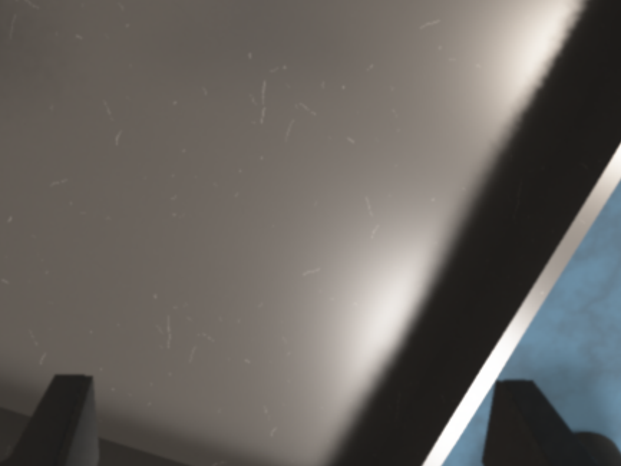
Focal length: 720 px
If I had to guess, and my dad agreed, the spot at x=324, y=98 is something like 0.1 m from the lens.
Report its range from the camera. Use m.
About 0.252 m.
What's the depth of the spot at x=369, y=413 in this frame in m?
About 0.313 m.
